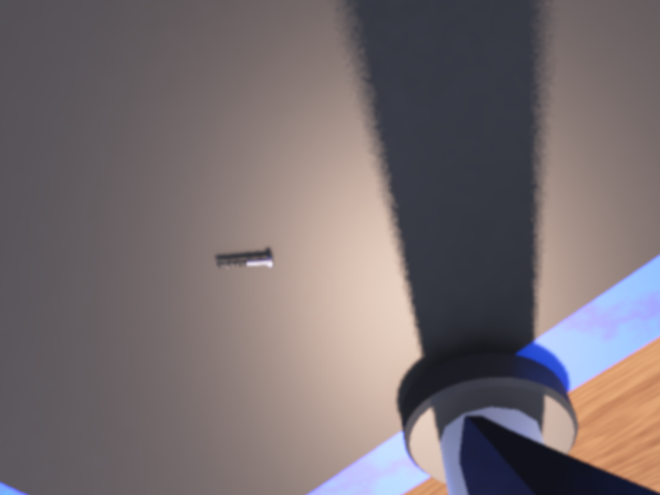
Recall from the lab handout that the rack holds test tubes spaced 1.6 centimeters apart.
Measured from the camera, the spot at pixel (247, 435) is 37.7 centimeters away.
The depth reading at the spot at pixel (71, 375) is 34.9 centimeters.
